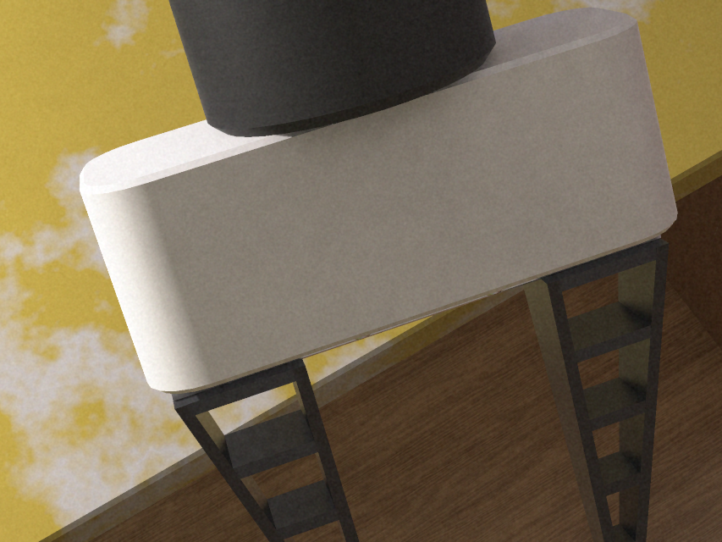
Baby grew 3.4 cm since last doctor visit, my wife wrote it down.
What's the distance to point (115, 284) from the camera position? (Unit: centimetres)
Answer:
Depth: 31.7 cm.
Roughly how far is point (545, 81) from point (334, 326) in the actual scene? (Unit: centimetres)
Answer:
About 7.5 cm apart.
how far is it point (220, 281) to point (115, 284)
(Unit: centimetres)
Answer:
Just about 2.6 cm.
